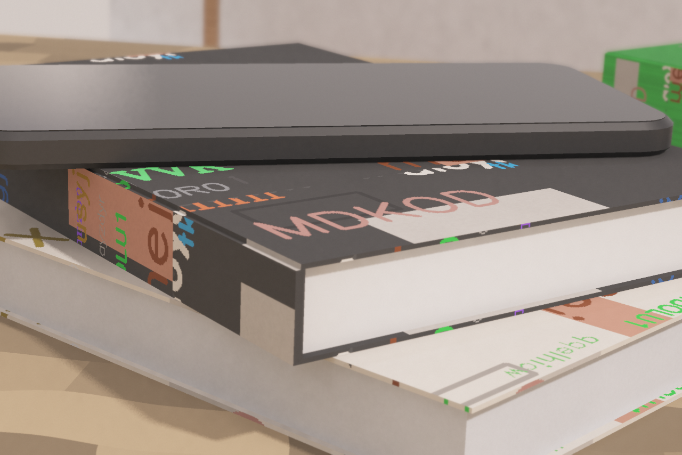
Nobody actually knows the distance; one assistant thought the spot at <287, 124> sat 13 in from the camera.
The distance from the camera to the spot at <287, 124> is 12.8 in.
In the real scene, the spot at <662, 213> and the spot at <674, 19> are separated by 150.2 in, point to point.
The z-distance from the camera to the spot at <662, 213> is 12.4 in.
